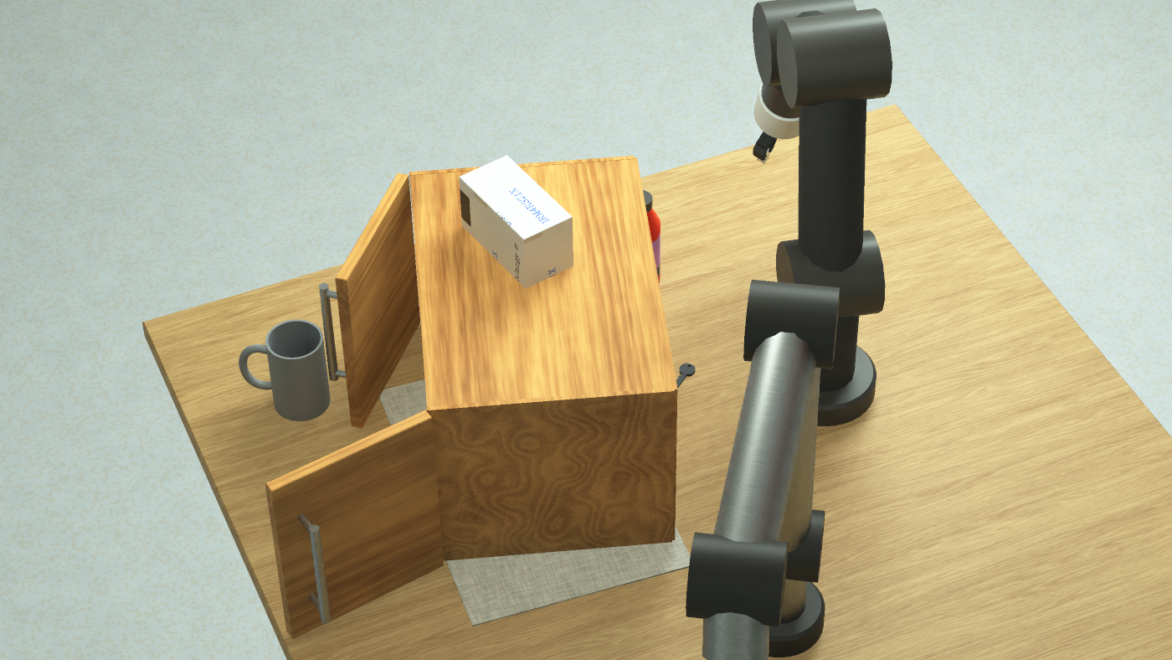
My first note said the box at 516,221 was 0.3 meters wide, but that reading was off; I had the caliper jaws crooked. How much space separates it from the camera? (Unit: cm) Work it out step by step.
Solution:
Physical size ≈ 9.4 cm
Endpoints: (487, 249), (545, 192)
Size in the image = √((545 - 487)² + (249 - 192)²) = 81 px
Focal length ≈ 2560 px
Depth = focal length · physical size / size in the image = 2560 · 9.4 / 81 = 297.1 cm
